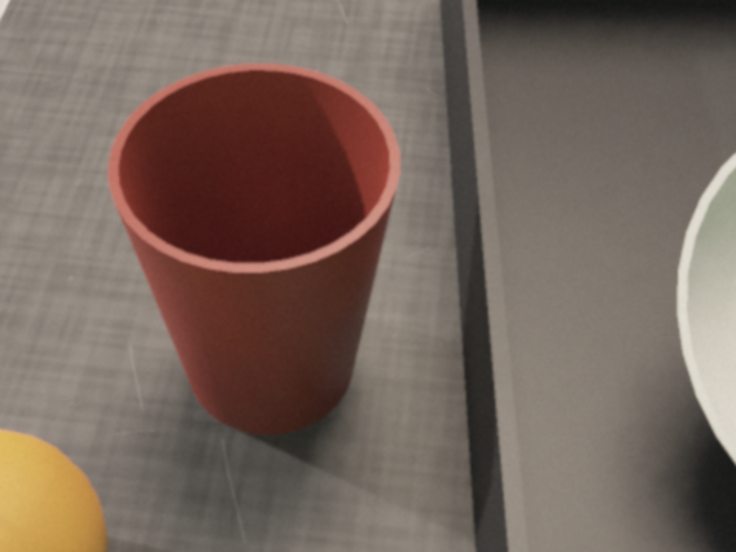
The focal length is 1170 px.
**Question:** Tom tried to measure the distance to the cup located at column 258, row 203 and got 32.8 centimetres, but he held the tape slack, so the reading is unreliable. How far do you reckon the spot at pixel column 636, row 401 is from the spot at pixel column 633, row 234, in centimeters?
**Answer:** 8.2

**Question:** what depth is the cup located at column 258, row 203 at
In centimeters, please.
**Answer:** 42.1

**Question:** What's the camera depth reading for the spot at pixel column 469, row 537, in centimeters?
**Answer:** 39.7

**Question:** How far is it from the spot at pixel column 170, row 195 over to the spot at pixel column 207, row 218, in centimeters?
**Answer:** 2.4

